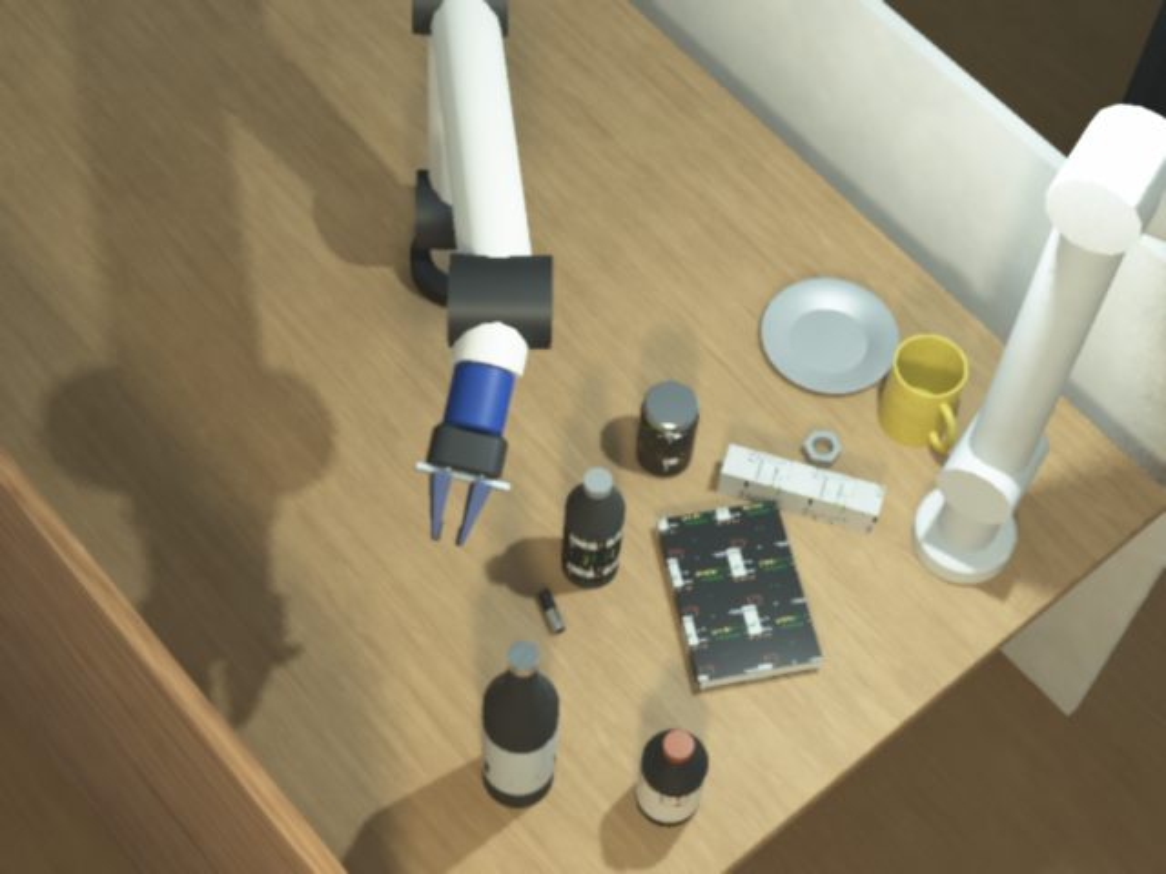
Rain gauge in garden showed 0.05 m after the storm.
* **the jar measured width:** 0.06 m.
